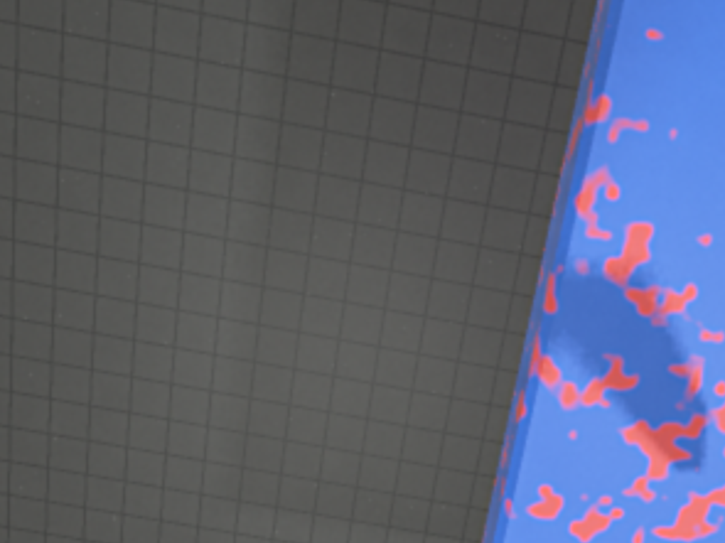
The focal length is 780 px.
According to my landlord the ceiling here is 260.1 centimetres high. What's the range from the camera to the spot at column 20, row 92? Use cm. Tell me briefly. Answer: Maybe 110.7 centimetres.
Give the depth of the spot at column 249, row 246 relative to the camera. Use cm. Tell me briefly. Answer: 110.4 centimetres, roughly.
